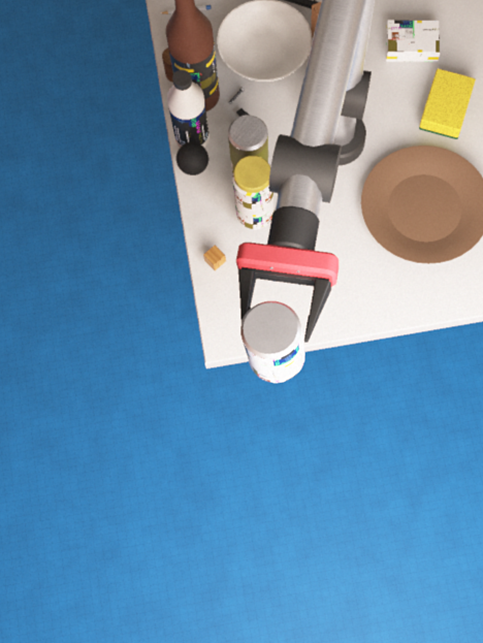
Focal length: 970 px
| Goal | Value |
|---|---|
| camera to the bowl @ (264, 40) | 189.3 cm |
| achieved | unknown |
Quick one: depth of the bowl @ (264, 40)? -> about 180.4 cm
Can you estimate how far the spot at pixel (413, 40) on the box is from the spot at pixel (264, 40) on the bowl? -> about 27 cm
